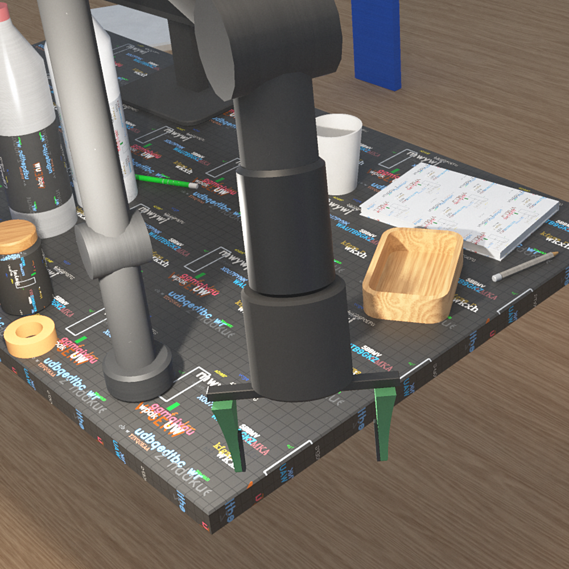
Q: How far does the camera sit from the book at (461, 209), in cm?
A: Roughly 141.7 cm.
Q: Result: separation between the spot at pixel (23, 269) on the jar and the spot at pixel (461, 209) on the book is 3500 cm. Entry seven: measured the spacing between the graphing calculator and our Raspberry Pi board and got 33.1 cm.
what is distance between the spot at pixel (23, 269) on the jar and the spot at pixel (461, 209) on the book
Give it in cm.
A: About 56.7 cm, going by the photo. Is 3500 cm a typo?
